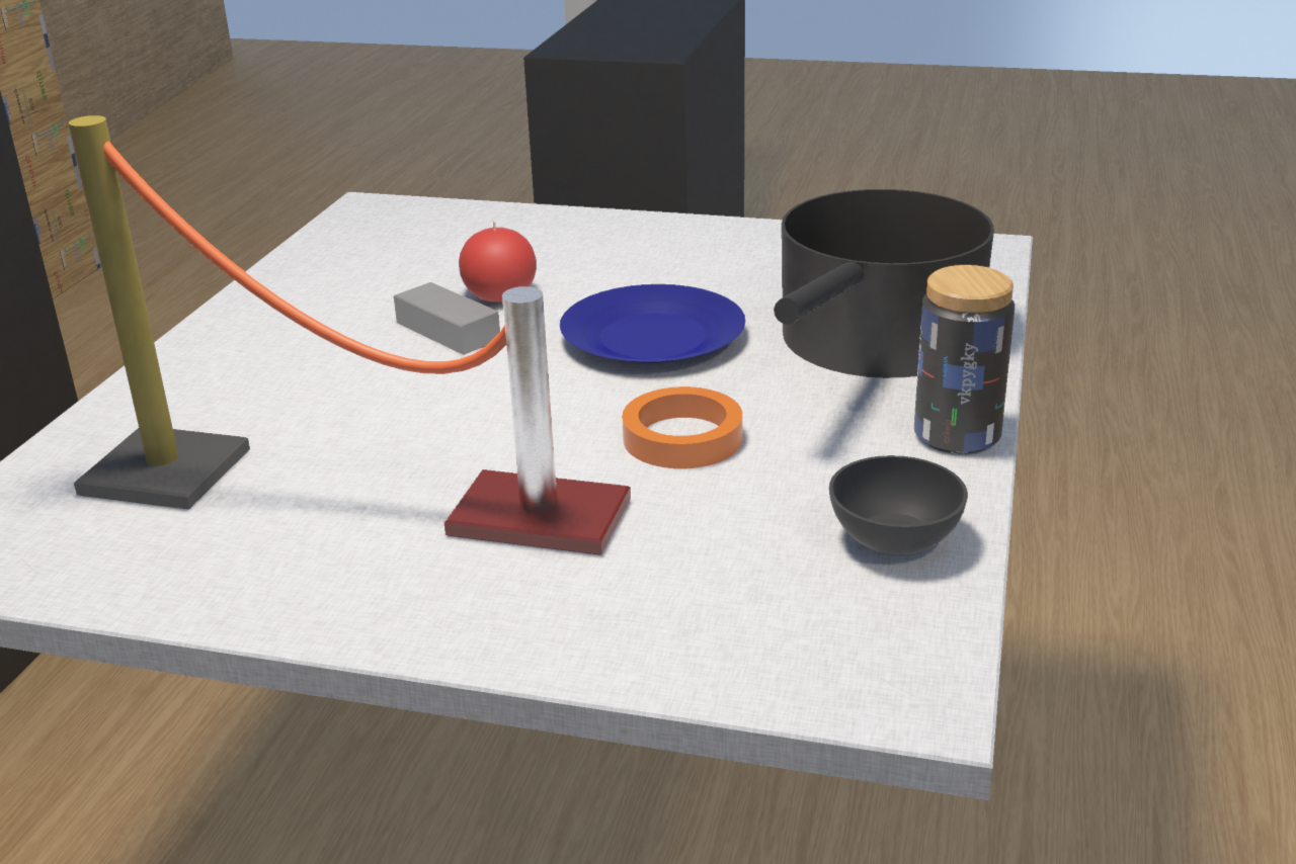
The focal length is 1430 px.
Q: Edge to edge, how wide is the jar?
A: about 7.3 centimeters
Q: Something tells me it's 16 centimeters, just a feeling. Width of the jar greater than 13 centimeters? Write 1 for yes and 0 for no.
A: 0
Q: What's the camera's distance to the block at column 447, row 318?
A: about 140.2 centimeters
